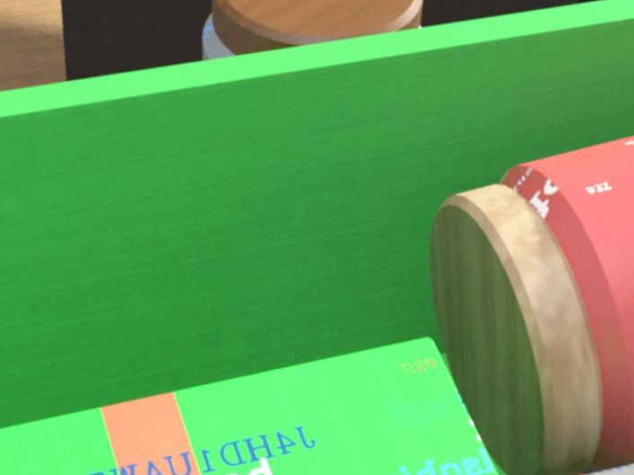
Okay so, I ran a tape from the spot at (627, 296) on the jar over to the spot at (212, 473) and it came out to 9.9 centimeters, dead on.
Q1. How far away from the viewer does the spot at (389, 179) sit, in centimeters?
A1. around 39.6 centimeters

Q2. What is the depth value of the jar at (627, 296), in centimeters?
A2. around 33 centimeters

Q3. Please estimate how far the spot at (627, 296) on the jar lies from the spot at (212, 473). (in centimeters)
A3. 9.9 centimeters

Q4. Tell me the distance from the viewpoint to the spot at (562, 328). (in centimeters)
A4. around 32.9 centimeters

